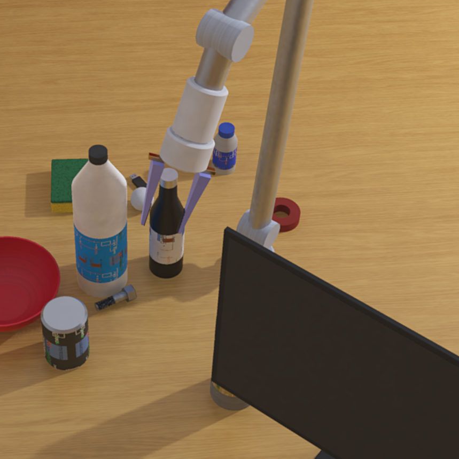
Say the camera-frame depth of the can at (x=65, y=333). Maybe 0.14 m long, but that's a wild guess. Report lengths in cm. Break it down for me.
Actual span ~ 12.4 cm
Edges: (62, 296), (68, 369)
Span in pixels = sqrt((68 - 62)**2 + (369 - 296)**2) = 73 px
Focal length ~ 1160 px
Depth = focal length * actual span / span in pixels = 1160 * 12.4 / 73 = 197.0 cm
